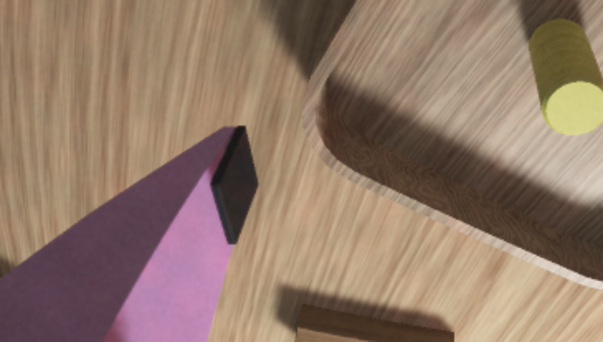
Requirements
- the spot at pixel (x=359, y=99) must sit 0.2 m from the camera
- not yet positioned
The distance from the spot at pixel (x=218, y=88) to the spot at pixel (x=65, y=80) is 0.078 m.
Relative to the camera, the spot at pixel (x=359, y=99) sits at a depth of 0.265 m.
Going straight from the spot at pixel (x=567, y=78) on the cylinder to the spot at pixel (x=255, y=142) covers 0.146 m.
